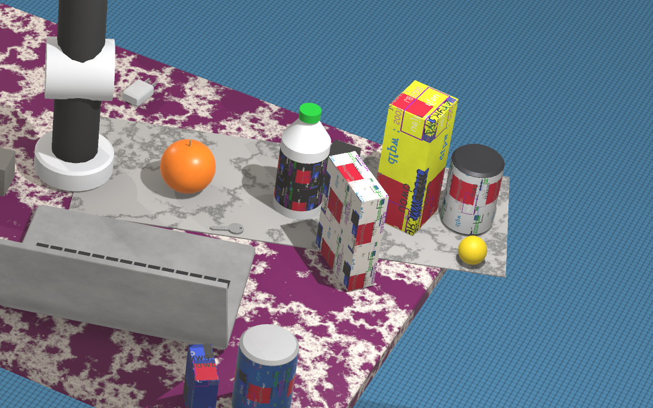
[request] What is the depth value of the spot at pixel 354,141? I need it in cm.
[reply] 327
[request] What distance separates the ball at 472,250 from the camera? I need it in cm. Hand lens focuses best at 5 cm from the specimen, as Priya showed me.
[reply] 306
